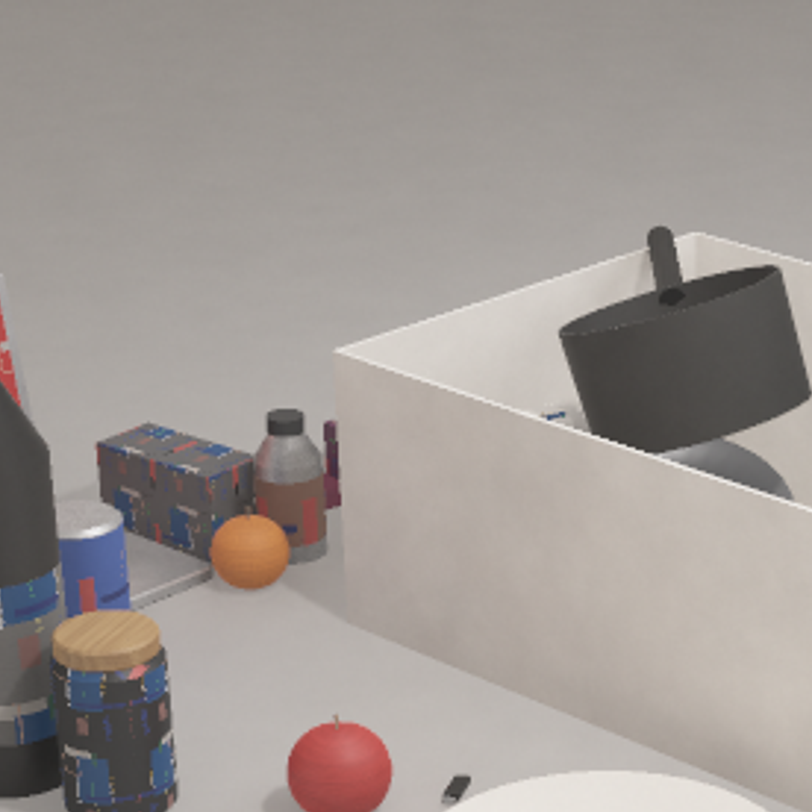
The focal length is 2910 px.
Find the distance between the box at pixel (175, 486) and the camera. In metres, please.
The box at pixel (175, 486) sits about 2.3 m away.

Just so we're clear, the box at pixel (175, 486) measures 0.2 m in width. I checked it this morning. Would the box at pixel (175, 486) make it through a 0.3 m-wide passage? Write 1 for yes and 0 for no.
1

